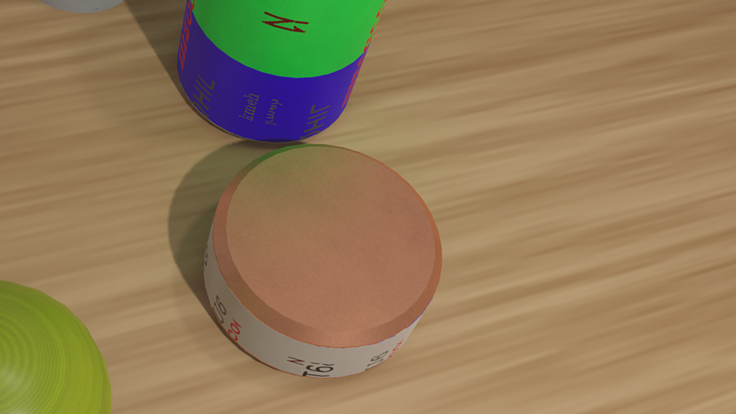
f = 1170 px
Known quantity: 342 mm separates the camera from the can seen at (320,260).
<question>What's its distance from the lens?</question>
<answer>342 mm</answer>
